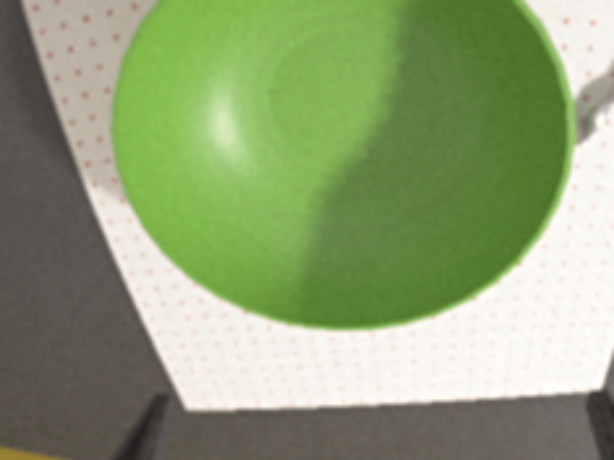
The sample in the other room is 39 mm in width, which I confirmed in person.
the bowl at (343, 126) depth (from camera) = 273 mm
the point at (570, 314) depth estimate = 330 mm
